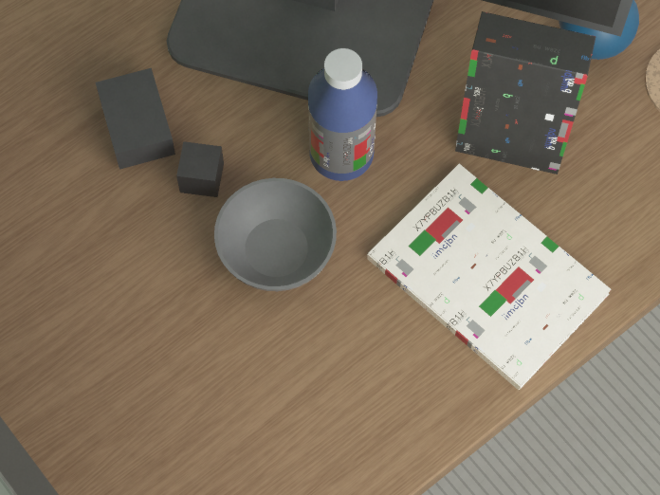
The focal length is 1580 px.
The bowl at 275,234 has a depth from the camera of 1.36 m.
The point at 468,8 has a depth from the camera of 1.45 m.
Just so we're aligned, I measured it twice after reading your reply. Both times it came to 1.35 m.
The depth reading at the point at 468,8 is 1.35 m.
